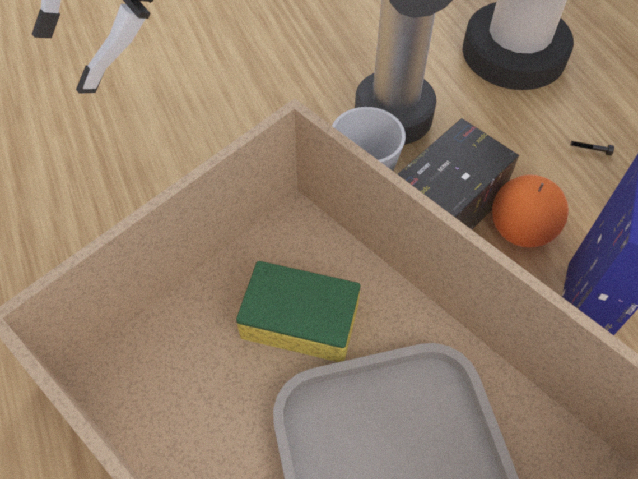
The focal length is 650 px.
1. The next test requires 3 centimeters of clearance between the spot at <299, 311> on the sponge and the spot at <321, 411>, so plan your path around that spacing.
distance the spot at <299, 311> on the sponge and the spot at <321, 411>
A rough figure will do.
The distance is about 8 centimeters.
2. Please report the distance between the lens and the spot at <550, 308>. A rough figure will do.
Maybe 47 centimeters.
